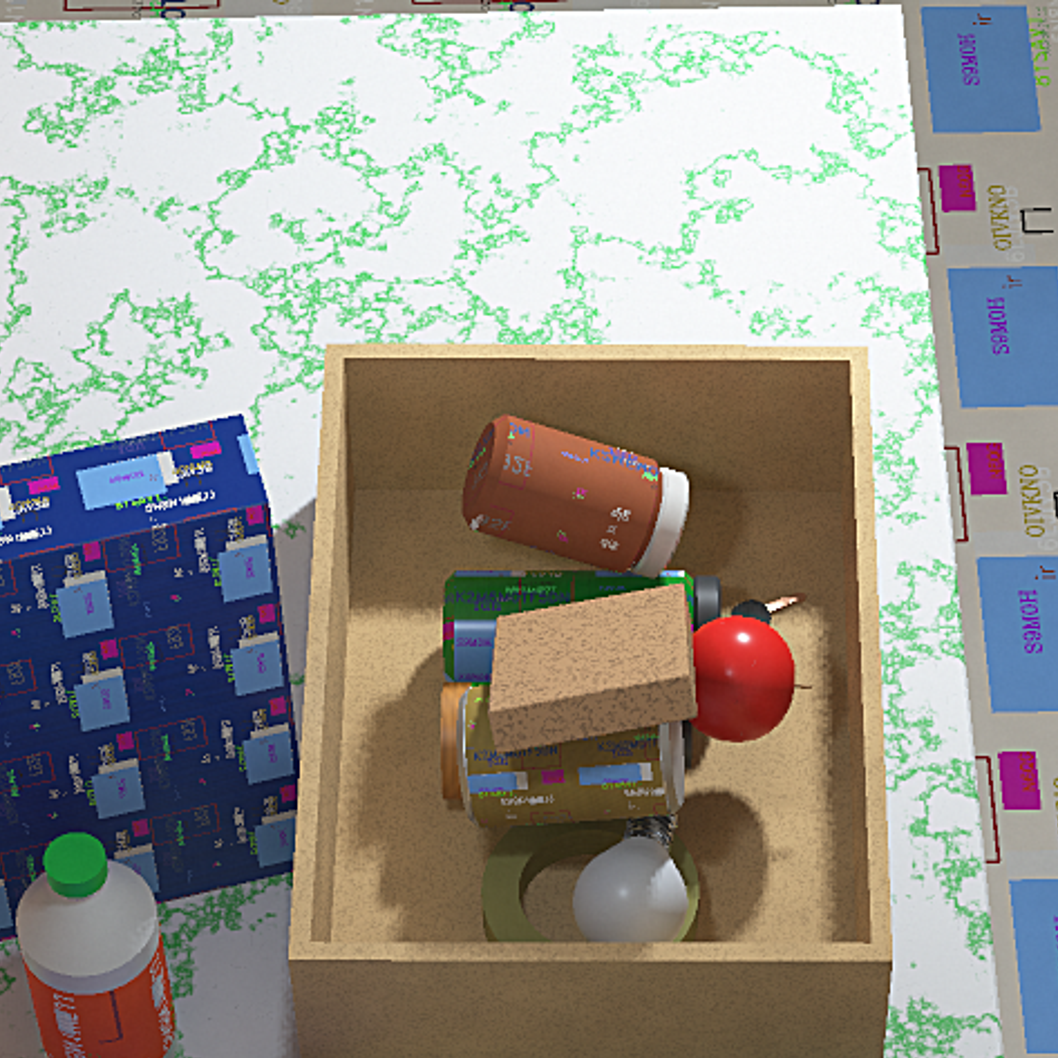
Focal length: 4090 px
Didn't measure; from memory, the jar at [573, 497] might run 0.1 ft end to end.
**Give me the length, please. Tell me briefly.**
About 0.4 ft.

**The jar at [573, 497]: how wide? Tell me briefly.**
It's about 0.2 ft across.

